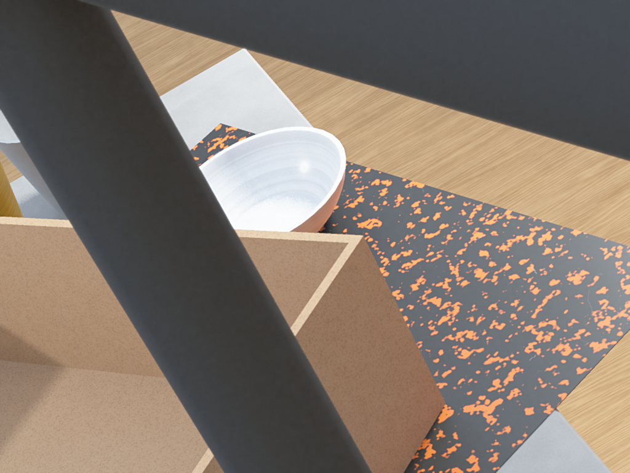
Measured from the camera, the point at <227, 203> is 138.1 centimeters away.
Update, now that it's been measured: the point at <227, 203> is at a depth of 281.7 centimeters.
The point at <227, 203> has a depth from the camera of 281.7 centimeters.
